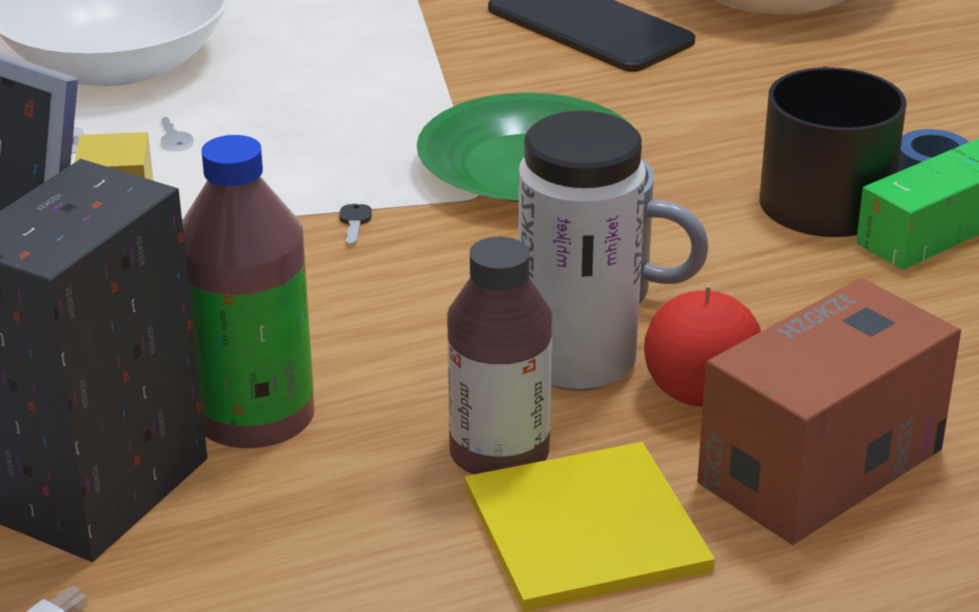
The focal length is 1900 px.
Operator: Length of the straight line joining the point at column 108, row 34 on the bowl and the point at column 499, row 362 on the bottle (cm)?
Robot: ~60.4 centimeters
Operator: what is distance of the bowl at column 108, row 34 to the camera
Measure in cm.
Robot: ~142.5 centimeters
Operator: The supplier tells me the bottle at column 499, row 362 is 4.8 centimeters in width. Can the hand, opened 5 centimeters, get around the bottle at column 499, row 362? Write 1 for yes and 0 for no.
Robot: 1
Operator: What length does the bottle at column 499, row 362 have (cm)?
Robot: ~11.3 centimeters
